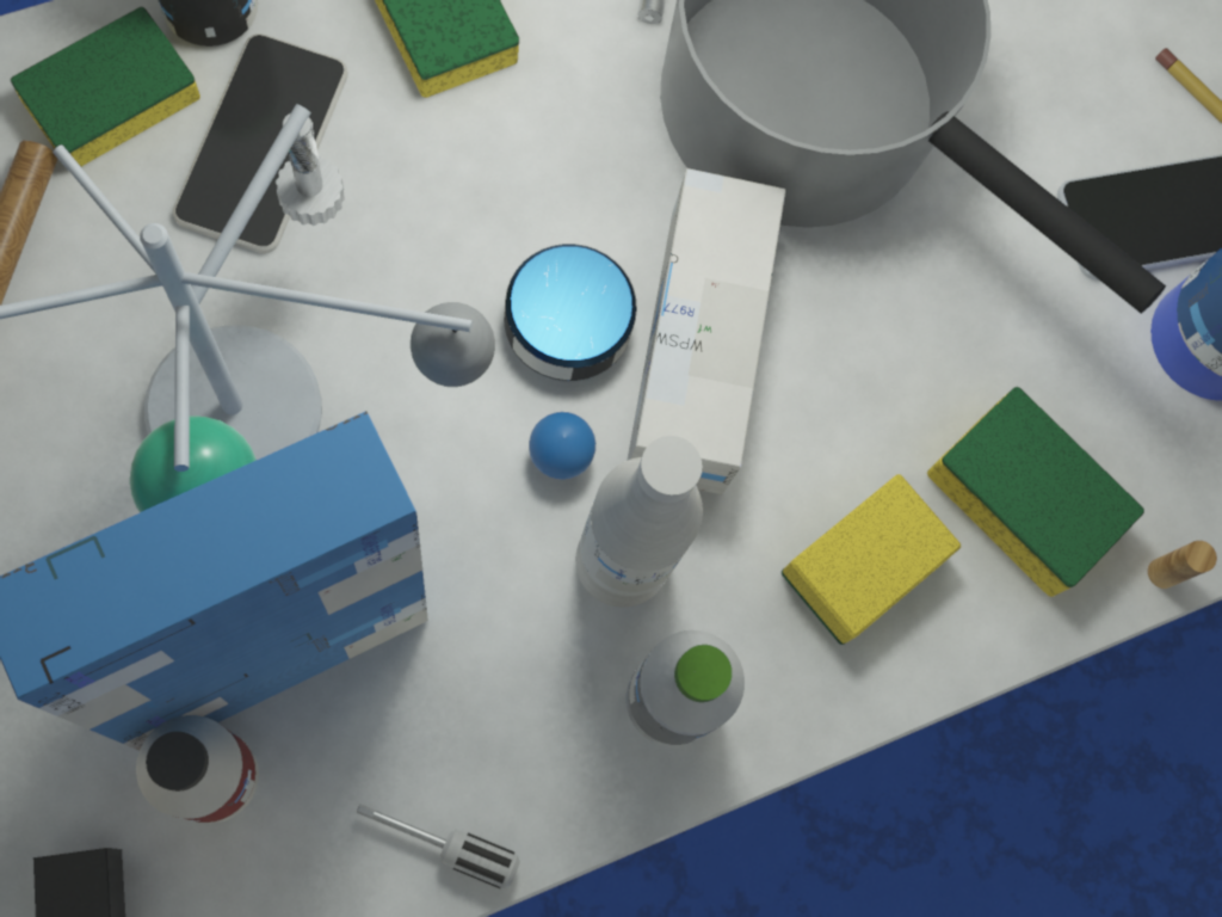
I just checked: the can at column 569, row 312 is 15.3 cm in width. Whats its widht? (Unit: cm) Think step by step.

Actual size: about 15.3 cm, as given
No estimate is needed, so the answer is 15.3 cm.
